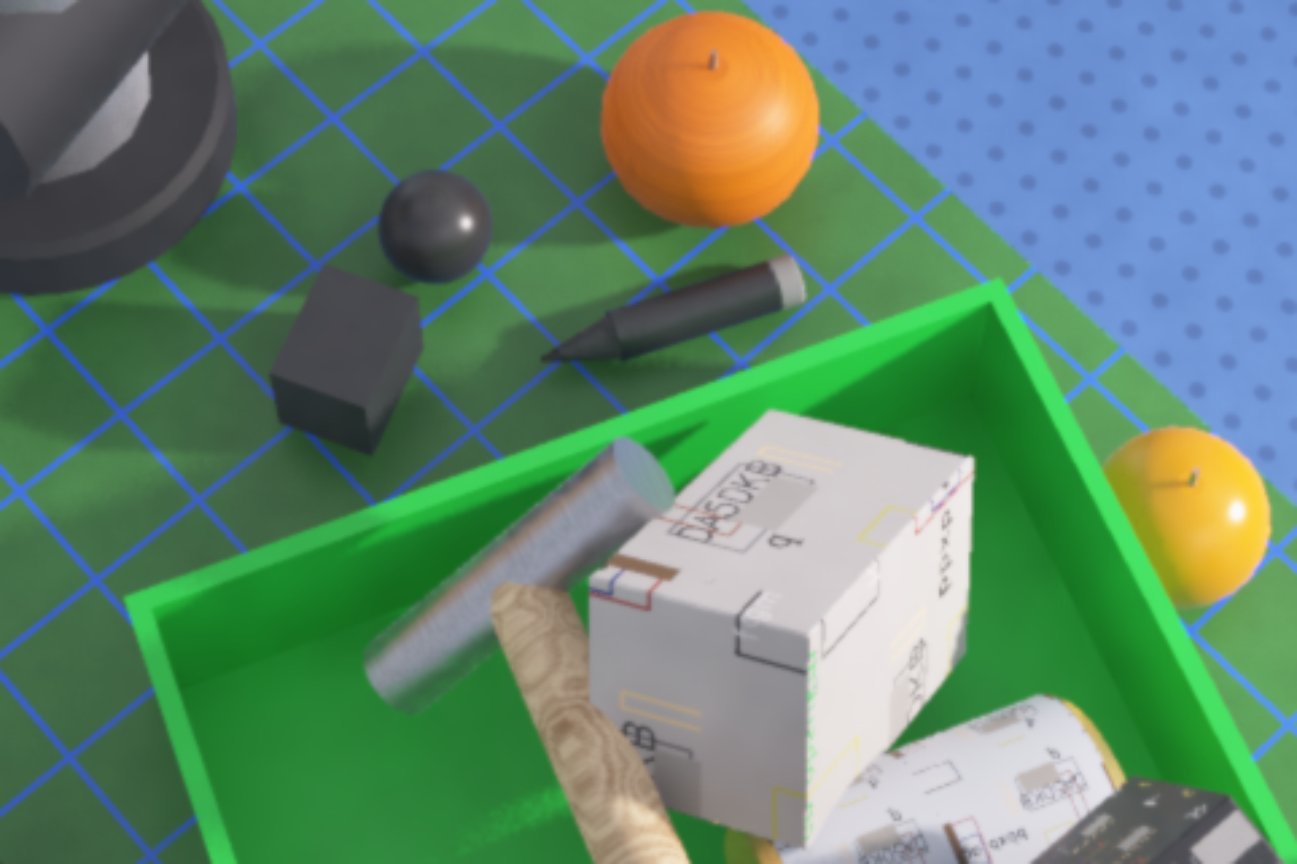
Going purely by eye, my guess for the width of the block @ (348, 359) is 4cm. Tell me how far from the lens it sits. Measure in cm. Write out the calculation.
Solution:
Actual span ≈ 4.3 cm
Endpoints: (291, 333), (403, 386)
Apparent span = √((403 - 291)² + (386 - 333)²) = 124 px
Focal length ≈ 3080 px
Depth = focal length × actual span / apparent span = 3080 × 4.3 / 124 = 106.8 cm
